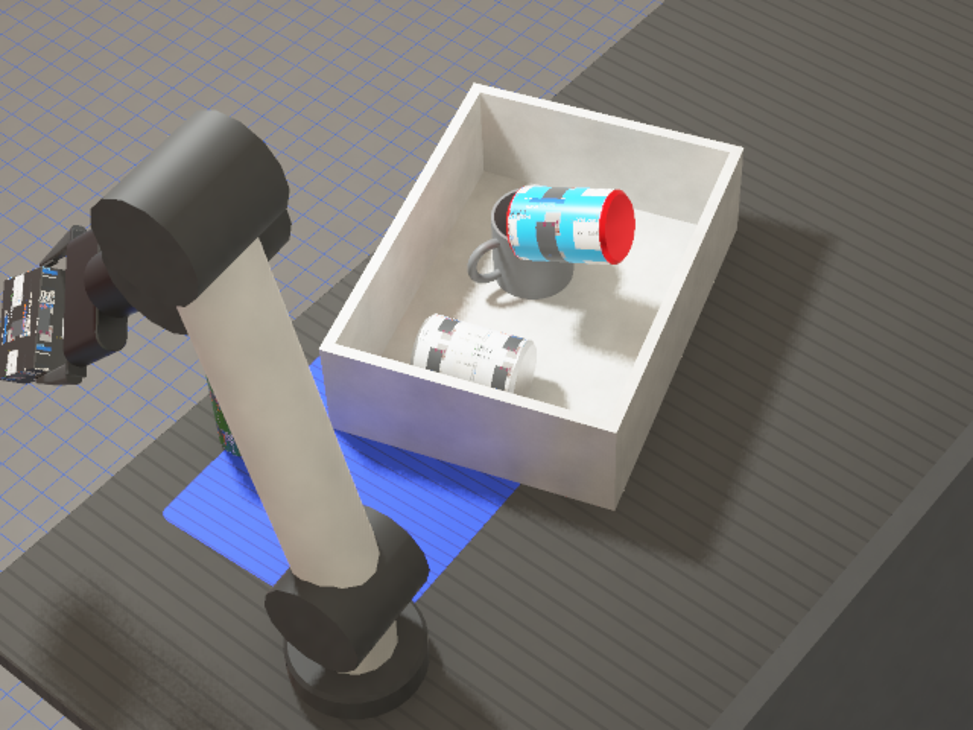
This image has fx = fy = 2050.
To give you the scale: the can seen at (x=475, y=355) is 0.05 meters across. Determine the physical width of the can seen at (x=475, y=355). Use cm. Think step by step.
Actual size = 5.0 cm, as given
Answer: 5.0 cm
